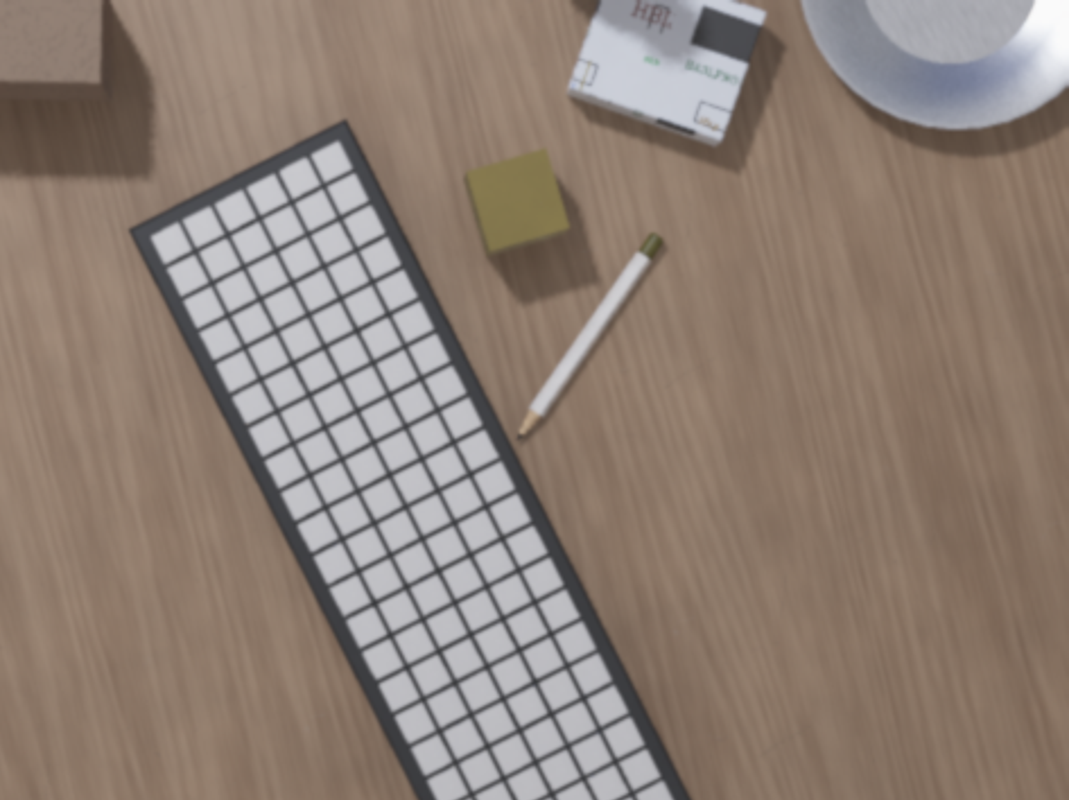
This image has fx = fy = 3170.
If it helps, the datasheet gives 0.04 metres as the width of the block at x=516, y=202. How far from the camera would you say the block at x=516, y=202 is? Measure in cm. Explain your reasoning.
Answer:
Actual size ≈ 4.0 cm (your figure)
Edge pixels: (475, 214), (556, 190)
Size in the image = √((556 − 475)² + (214 − 190)²) = 84 px
Depth = focal length × actual size ÷ size in the image = 3170 × 4.0 ÷ 84 = 151.0 cm
